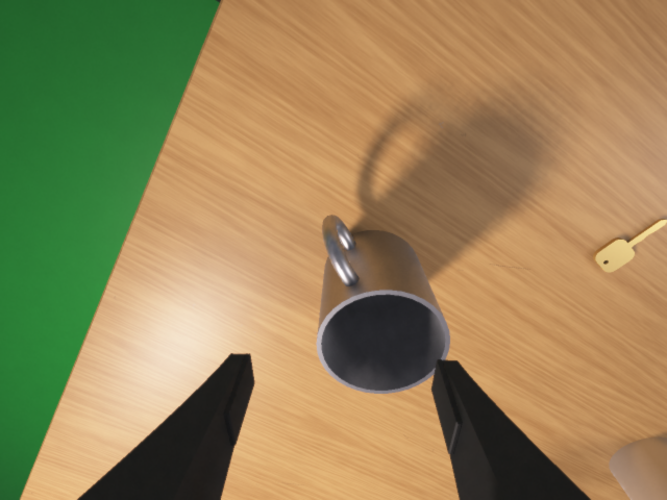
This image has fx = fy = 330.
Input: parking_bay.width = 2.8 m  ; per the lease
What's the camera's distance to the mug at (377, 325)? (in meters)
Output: 0.289 m.
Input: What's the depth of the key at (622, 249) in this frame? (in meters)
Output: 0.272 m.
